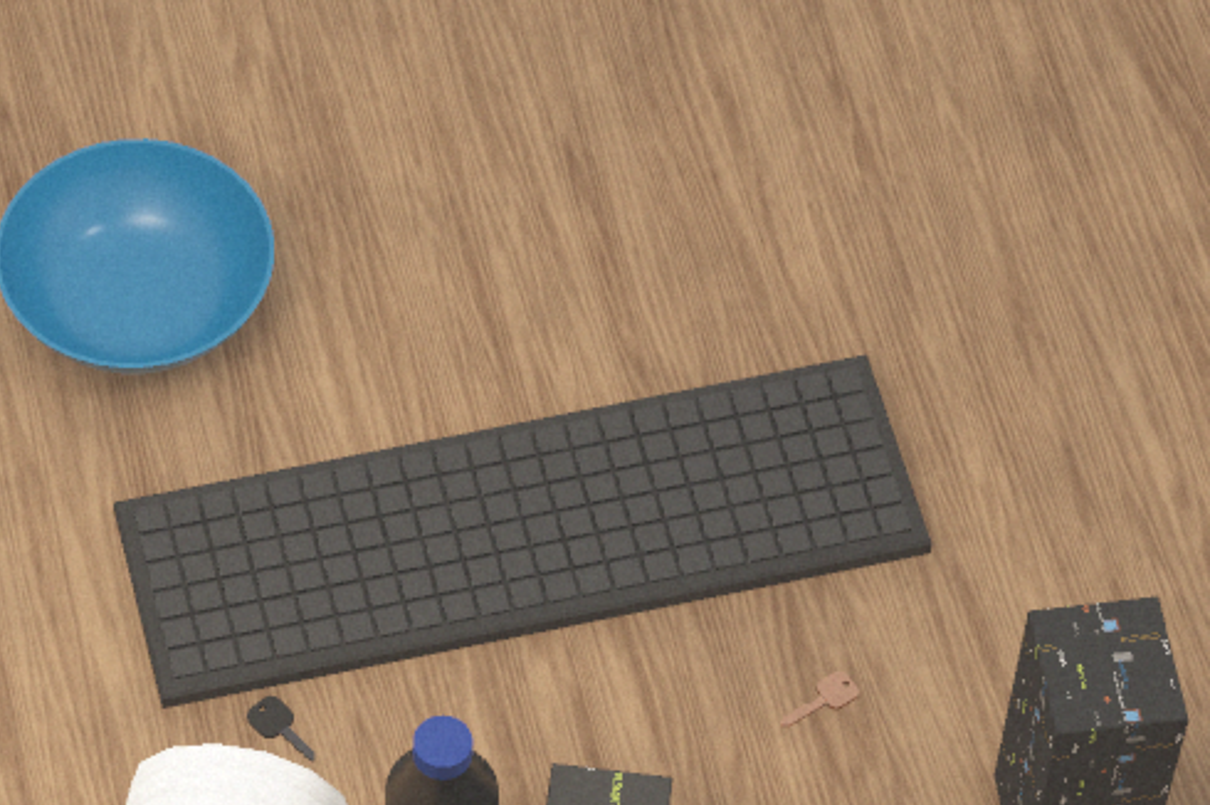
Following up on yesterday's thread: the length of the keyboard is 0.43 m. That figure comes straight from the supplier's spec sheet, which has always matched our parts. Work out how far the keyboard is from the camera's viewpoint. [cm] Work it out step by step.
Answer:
Real size = 43.0 cm (given)
Opposite edges: (140, 605), (900, 453)
Size in pixels = √((900 - 140)² + (605 - 453)²) = 775 px
Focal length ≈ 5010 px
Distance = focal length · real size / size in pixels = 5010 · 43.0 / 775 = 278.0 cm
